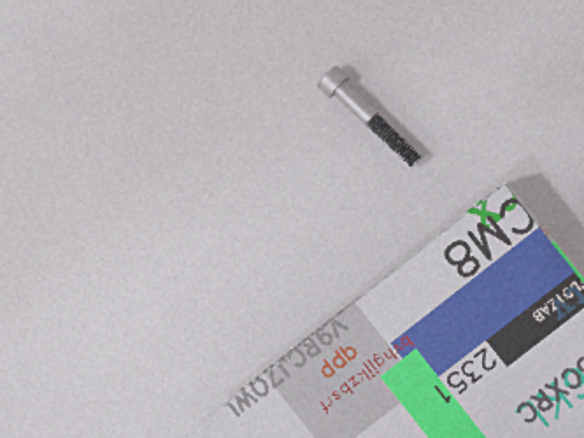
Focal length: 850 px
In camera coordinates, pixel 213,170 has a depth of 11 inches.
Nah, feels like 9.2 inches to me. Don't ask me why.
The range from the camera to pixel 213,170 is 11 inches.
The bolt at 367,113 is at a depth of 10.4 inches.
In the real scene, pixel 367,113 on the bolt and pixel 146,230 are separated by 3.2 inches, point to point.
